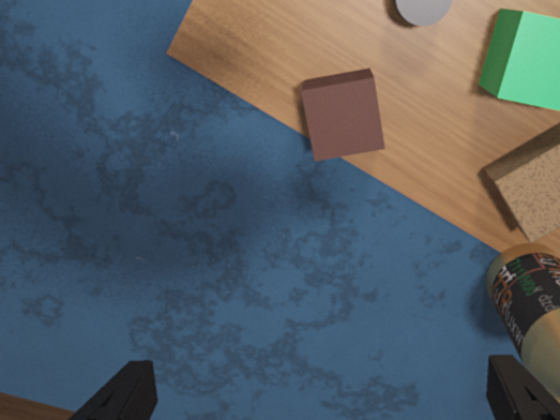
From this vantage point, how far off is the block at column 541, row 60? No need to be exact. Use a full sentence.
The camera sees the block at column 541, row 60 at a depth of 29 cm.
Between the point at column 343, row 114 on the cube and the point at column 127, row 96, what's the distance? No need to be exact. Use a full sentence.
Taking depth into account, the point at column 343, row 114 on the cube and the point at column 127, row 96 are 13 cm apart.
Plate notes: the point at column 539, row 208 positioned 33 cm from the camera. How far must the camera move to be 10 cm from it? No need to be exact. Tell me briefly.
That would be 23 cm.
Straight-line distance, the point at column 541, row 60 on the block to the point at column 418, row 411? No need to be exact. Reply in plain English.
Straight-line distance, the point at column 541, row 60 on the block to the point at column 418, row 411: 26 cm.
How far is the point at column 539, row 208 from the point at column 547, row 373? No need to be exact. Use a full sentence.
Measured in 3D, the distance from the point at column 539, row 208 to the point at column 547, row 373 is 10 cm.
